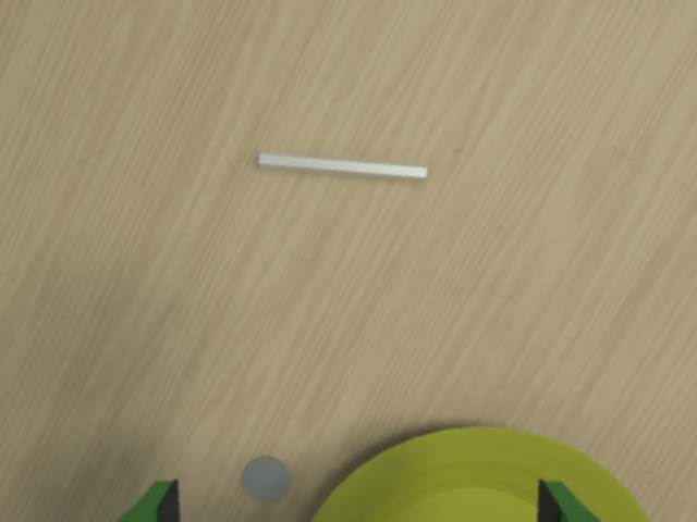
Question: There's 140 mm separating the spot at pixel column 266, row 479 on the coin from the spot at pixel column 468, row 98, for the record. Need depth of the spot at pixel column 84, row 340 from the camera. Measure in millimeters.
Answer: 205 mm.

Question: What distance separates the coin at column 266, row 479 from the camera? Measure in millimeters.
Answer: 209 mm.

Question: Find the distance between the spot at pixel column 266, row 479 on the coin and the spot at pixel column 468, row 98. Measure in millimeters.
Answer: 140 mm.

